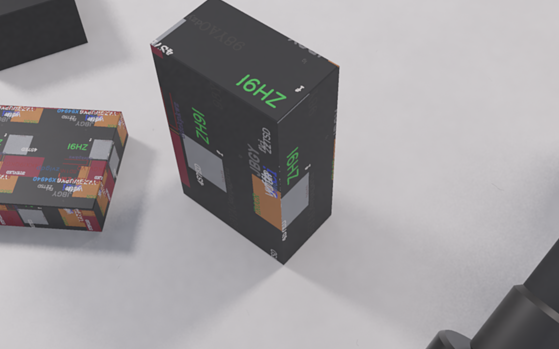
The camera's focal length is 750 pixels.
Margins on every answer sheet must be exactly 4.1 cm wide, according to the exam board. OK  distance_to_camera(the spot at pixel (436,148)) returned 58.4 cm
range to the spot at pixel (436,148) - 58.4 cm.
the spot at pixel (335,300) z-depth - 50.8 cm.
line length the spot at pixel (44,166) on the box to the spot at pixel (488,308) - 32.9 cm.
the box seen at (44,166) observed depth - 54.5 cm.
